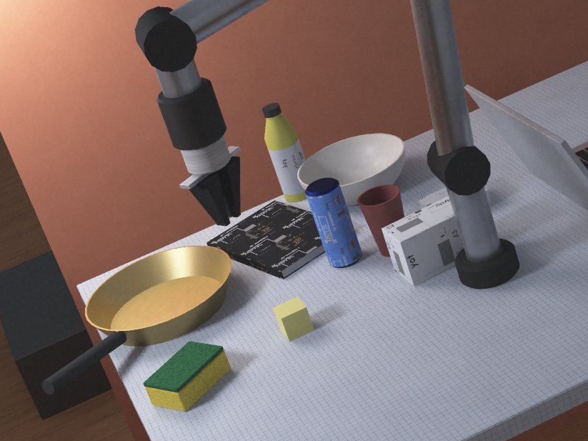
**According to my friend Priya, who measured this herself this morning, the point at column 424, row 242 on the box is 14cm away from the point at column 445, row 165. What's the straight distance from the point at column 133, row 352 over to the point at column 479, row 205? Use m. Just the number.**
0.47

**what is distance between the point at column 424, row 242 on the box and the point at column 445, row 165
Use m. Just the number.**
0.14

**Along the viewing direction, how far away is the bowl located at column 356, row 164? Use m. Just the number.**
2.04

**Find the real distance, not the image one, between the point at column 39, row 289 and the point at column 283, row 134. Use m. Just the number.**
1.62

